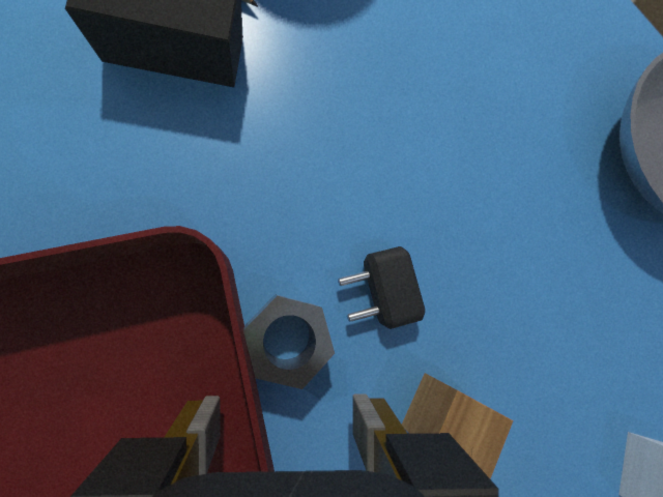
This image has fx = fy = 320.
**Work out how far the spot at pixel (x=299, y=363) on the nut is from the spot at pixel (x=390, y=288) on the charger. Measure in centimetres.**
5.9

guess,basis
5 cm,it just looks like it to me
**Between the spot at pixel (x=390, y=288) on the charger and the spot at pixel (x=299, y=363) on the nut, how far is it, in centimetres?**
5.9

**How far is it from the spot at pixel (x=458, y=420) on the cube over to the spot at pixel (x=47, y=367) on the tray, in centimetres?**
19.3

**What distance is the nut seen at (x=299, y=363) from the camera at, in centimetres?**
15.2

